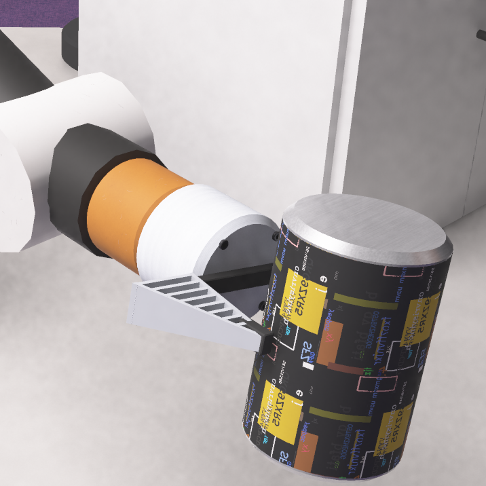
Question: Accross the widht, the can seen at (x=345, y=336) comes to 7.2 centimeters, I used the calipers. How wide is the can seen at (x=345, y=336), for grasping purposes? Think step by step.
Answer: True span = 7.2 cm, as given
So the width is 7.2 cm.
